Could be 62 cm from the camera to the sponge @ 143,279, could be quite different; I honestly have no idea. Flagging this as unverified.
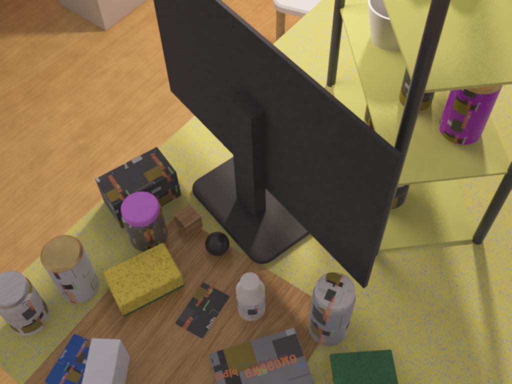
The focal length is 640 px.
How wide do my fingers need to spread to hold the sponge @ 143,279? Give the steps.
Distance from the camera ≈ 104.2 cm
Edge pixels: (112, 294), (175, 263)
Size in pixels = √((175 − 112)² + (294 − 263)²) = 70 px
Real size = distance from the camera × size in pixels / focal length = 104.2 × 70 / 640 = 11.4 cm
